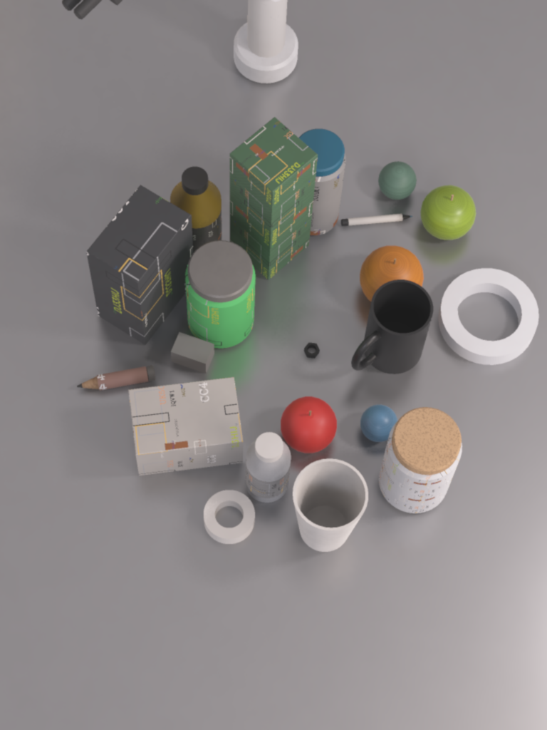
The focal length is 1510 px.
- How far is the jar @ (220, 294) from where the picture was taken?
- 166 cm
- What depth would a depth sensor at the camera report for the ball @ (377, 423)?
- 170 cm
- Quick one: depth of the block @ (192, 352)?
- 174 cm
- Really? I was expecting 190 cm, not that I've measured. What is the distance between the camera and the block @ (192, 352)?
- 174 cm
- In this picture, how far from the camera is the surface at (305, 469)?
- 160 cm
